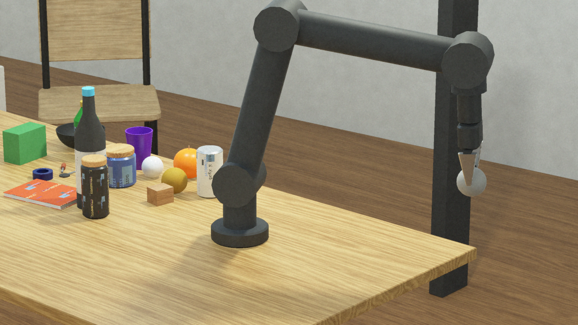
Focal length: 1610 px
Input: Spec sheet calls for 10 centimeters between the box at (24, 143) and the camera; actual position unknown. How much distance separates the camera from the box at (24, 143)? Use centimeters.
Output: 428 centimeters
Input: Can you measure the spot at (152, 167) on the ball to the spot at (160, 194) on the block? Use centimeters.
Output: 19 centimeters
